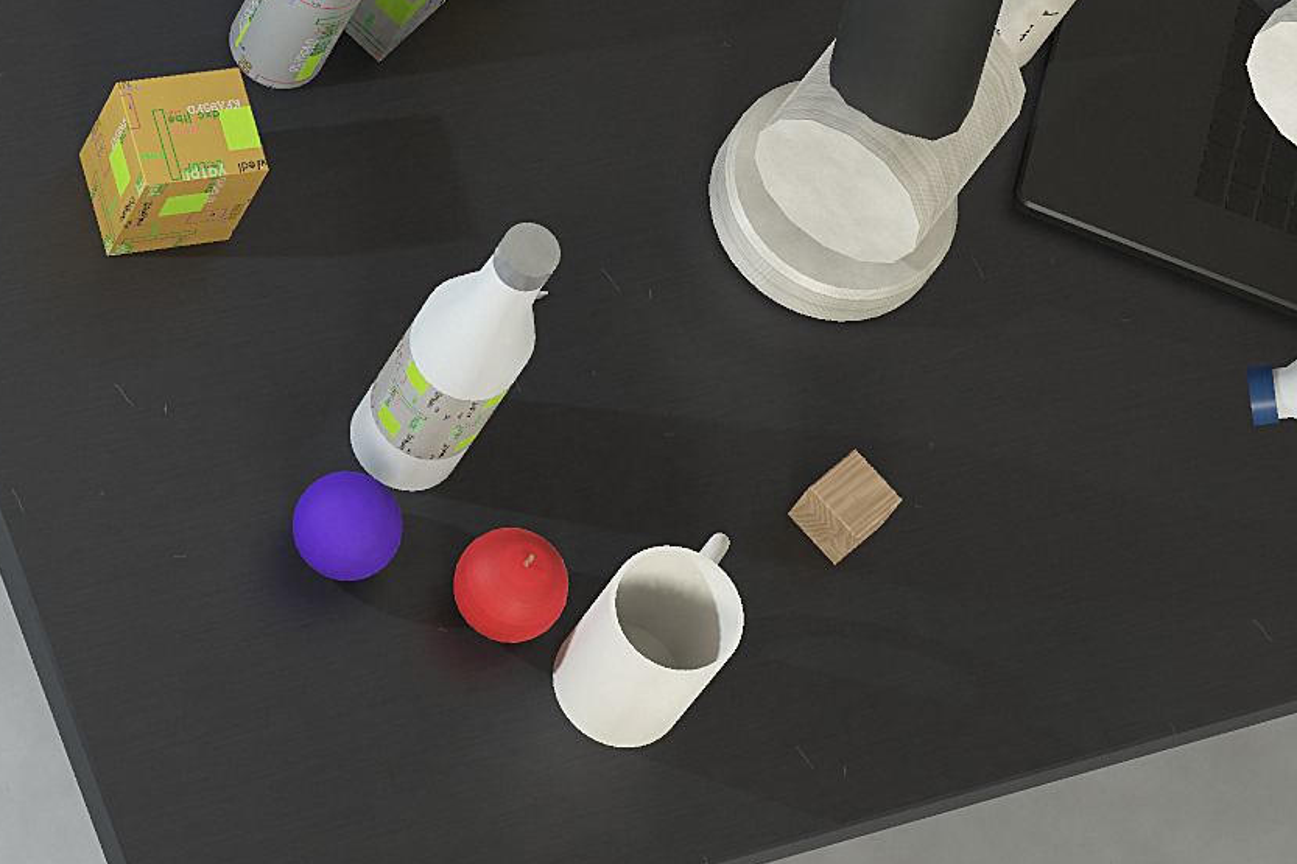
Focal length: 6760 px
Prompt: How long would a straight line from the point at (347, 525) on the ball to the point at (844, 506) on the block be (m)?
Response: 0.28

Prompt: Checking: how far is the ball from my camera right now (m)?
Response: 3.46

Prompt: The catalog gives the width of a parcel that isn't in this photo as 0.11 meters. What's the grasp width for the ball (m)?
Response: 0.06

